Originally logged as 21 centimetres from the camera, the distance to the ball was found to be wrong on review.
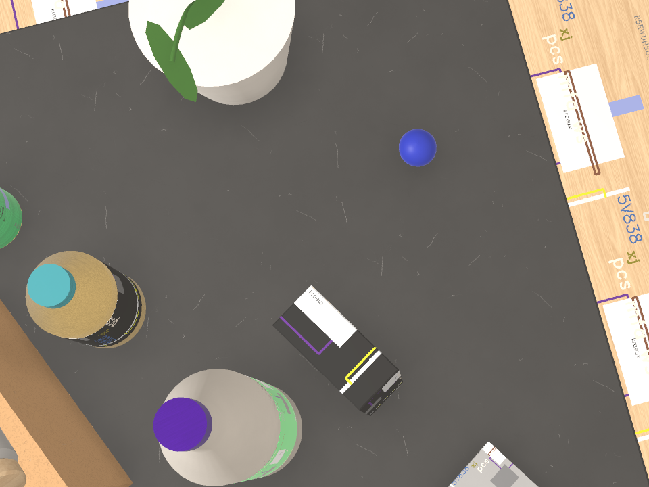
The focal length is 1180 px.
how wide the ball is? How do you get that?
Depth ≈ 96.7 cm
Endpoints: (399, 147), (436, 147)
Span in the image = 436 - 399 = 37 px
True span = depth × span in the image / focal length = 96.7 × 37 / 1180 = 3.0 cm
